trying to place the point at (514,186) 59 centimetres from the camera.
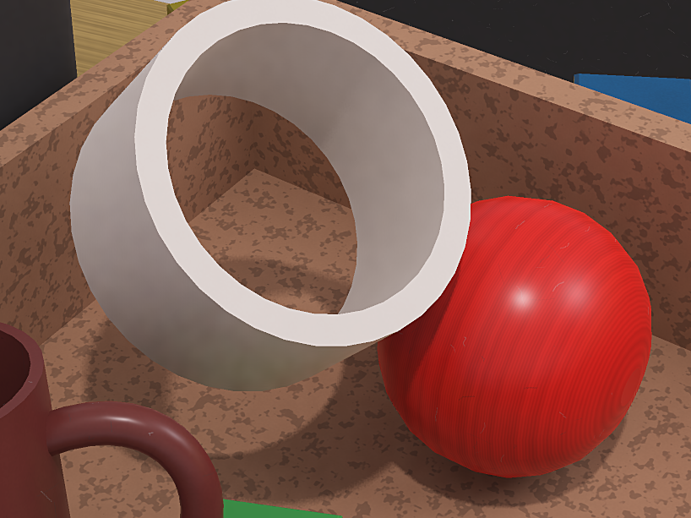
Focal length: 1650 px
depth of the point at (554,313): 42 centimetres.
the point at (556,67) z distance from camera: 233 centimetres.
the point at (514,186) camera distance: 52 centimetres.
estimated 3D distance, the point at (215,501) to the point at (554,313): 11 centimetres.
